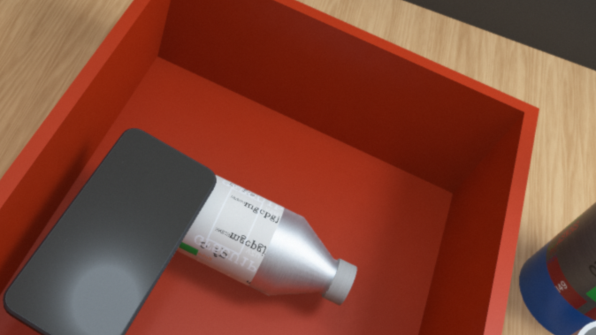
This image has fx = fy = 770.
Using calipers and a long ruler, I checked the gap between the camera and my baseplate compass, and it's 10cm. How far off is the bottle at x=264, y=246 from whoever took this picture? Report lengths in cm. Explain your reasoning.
Real span ~ 5.9 cm
Endpoints: (254, 288), (292, 211)
Span in the image = sqrt((292 - 254)**2 + (288 - 211)**2) = 86 px
Depth = focal length * real span / span in the image = 770 * 5.9 / 86 = 52.8 cm
